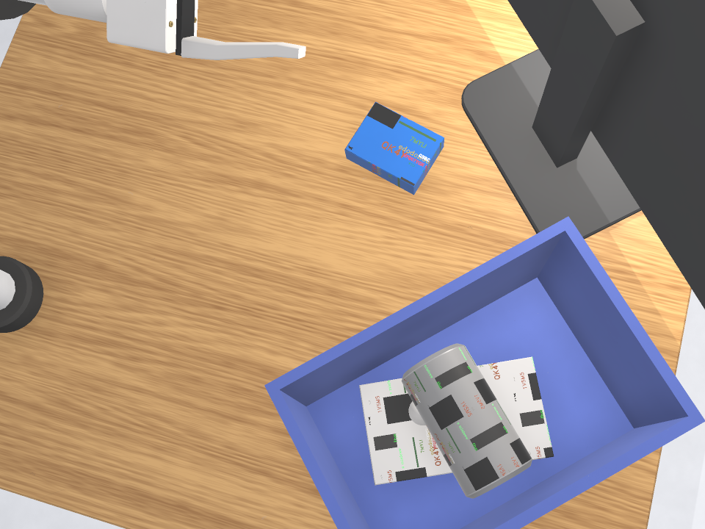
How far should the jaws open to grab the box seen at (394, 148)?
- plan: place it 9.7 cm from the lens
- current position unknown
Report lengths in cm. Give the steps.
Depth: about 87.0 cm
Edge pixels: (358, 128), (430, 167)
Apparent size = sqrt((430 - 358)^2 + (167 - 128)^2) = 82 px
Focal length: about 790 px
True size = depth * apparent size / focal length = 87.0 * 82 / 790 = 9.0 cm
